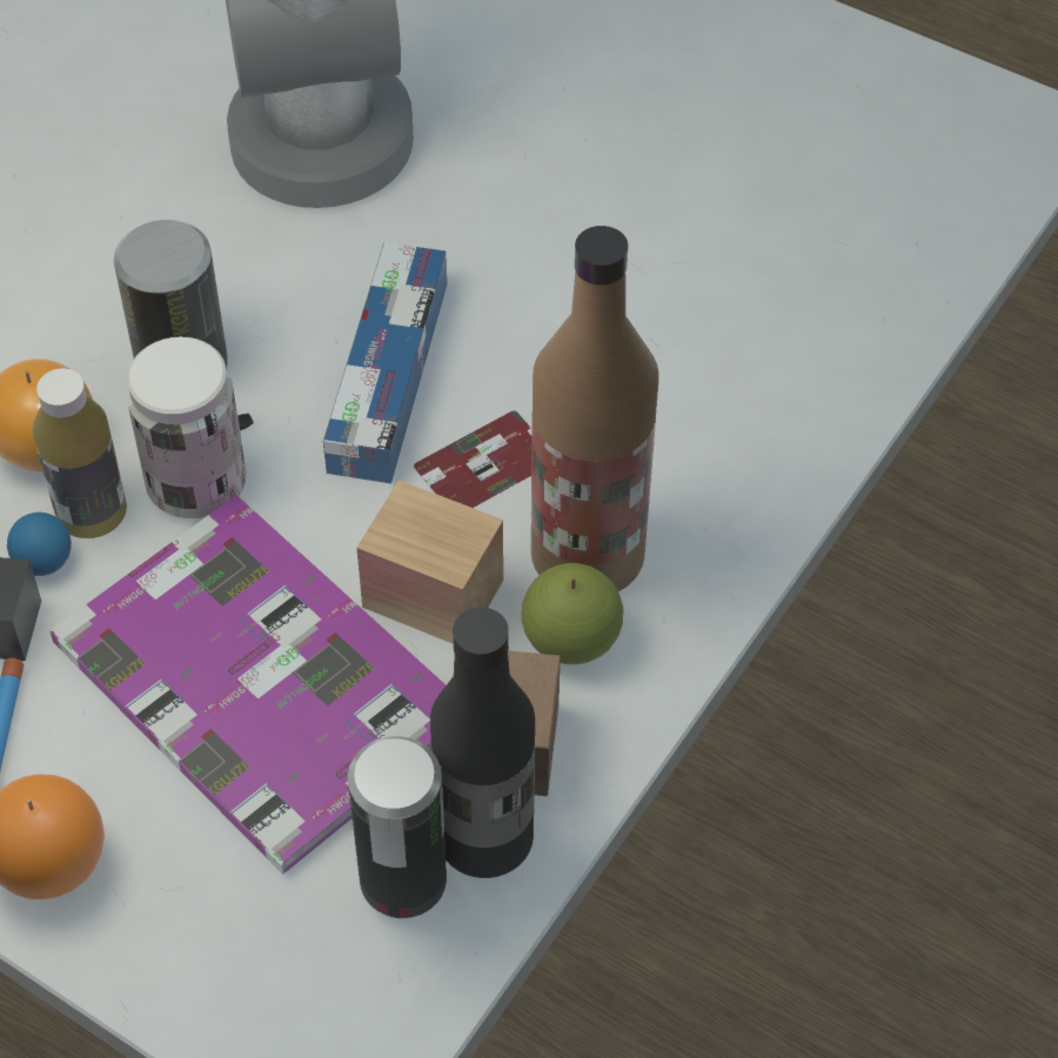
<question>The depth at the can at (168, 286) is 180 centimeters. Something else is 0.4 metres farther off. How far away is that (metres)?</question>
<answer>Going by the figure you gave, it's 2.2 metres.</answer>
